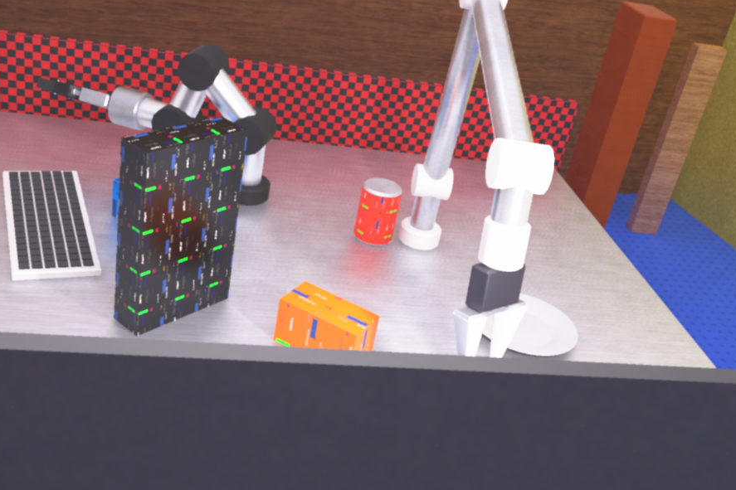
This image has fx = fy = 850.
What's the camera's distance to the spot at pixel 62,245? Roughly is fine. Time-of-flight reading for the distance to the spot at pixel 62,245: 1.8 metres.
Using the given value, 1.8 metres.
